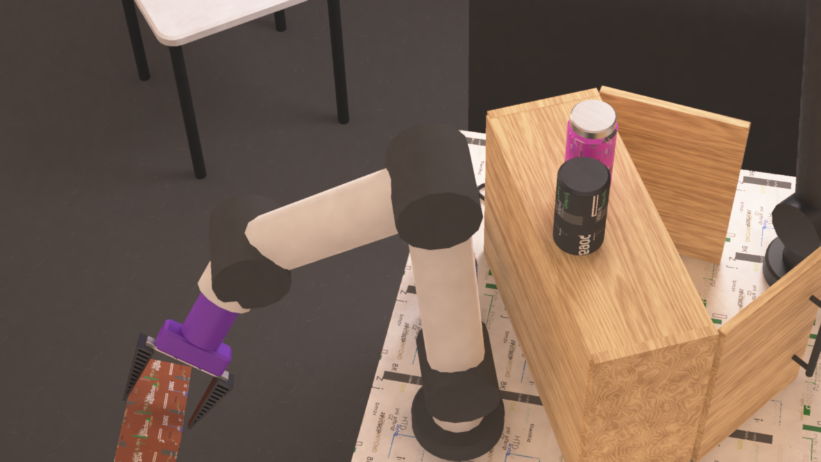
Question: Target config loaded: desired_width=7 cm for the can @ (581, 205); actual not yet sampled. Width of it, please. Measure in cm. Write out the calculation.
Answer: Distance from the camera ≈ 184.5 cm
Endpoints: (555, 203), (607, 208)
Size in pixels = √((607 - 555)² + (208 - 203)²) = 52 px
Focal length ≈ 1490 px
Real size = distance from the camera × size in pixels / focal length = 184.5 × 52 / 1490 = 6.4 cm
